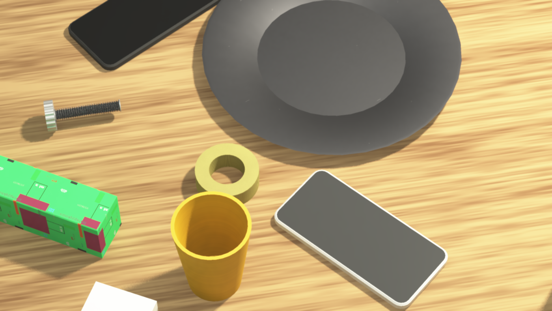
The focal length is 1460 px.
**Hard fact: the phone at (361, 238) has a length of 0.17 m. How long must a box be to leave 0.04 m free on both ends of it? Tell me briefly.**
It works out to 0.25 m.

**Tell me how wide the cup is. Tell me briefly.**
The span of the cup from edge to edge is 0.07 m.

